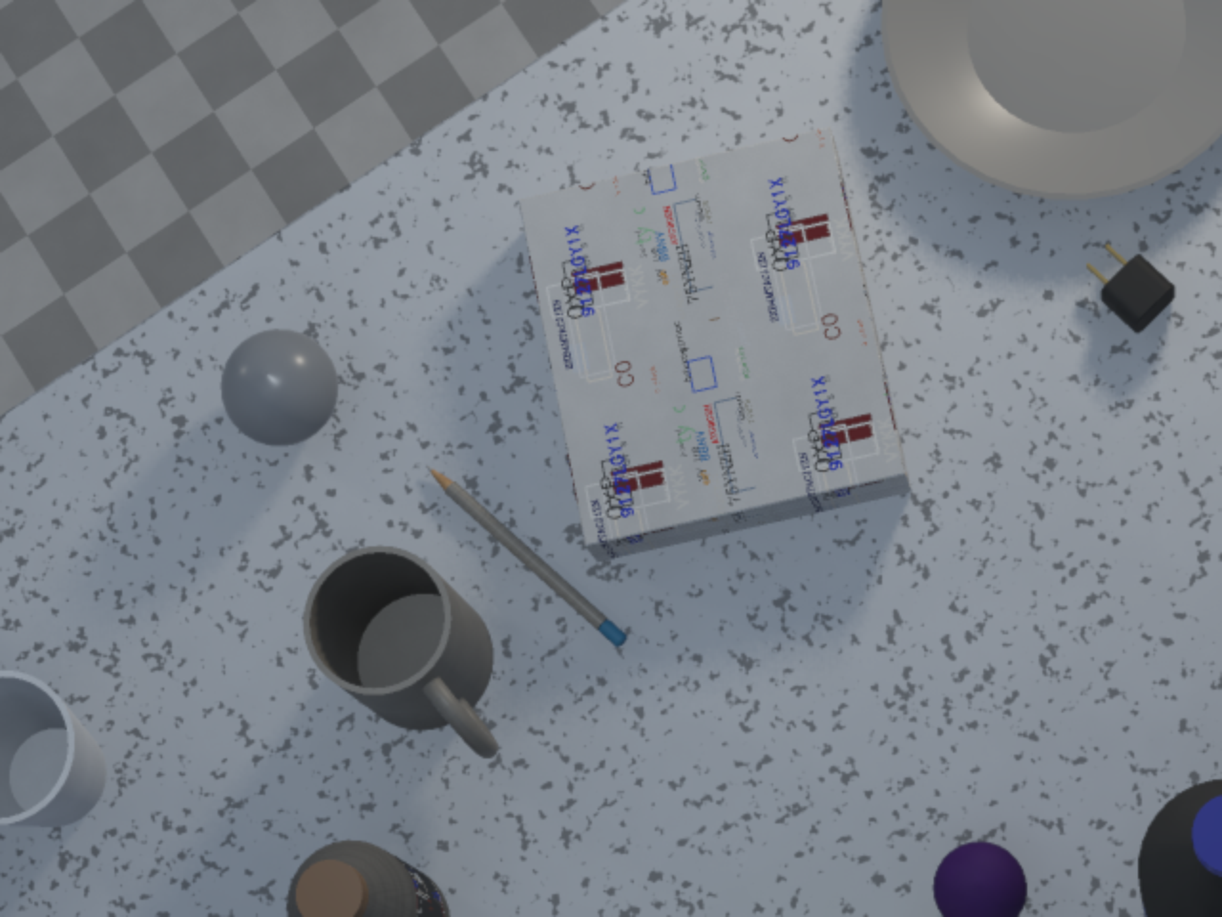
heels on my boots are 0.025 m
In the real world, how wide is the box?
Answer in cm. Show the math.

Distance from the camera ≈ 175.9 cm
Edges: (552, 379), (871, 309)
Apparent size = √((871 - 552)² + (379 - 309)²) = 327 px
Focal length ≈ 3720 px
Actual size = distance from the camera · apparent size / focal length = 175.9 · 327 / 3720 = 15.5 cm
